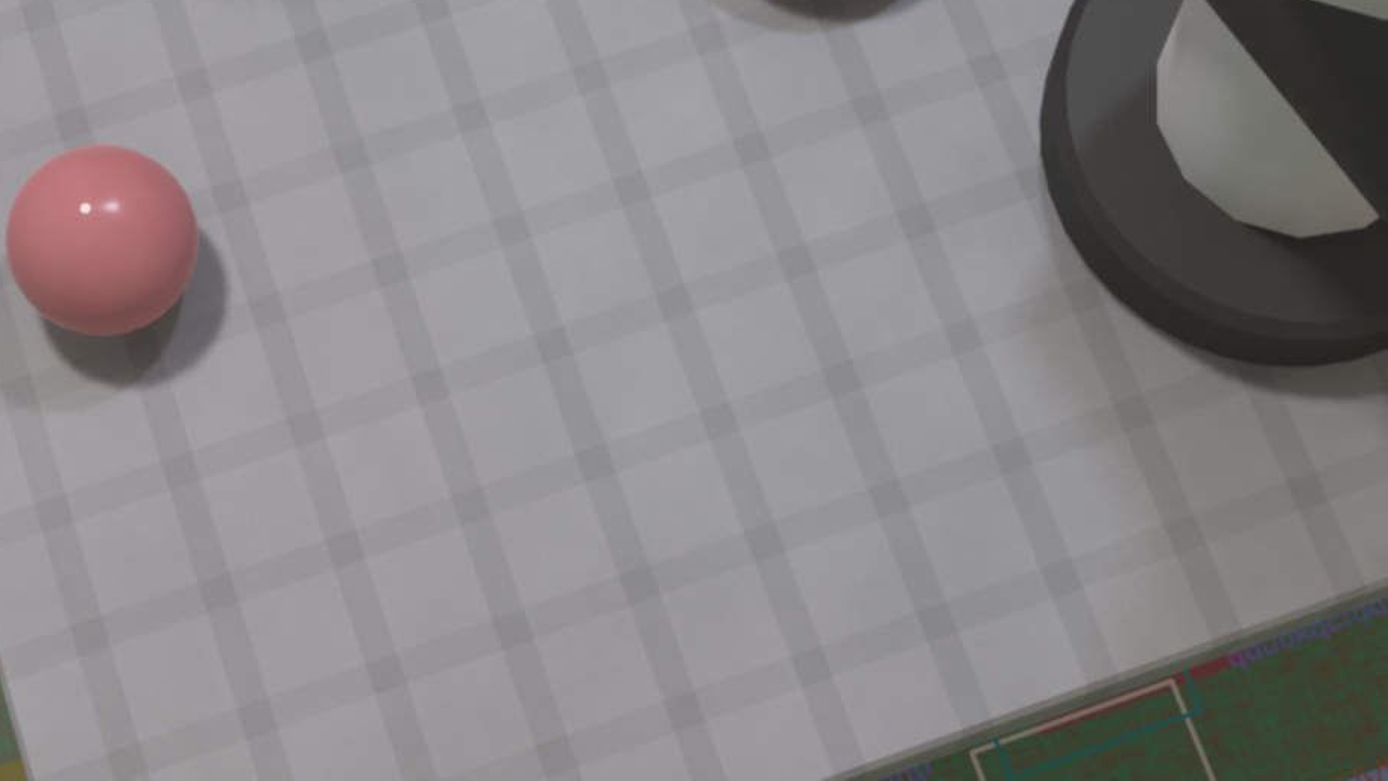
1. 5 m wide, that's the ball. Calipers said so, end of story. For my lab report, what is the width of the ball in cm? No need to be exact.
Roughly 5 centimetres. The 5 m figure must have the wrong number or unit.
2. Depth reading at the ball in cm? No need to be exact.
~83 centimetres
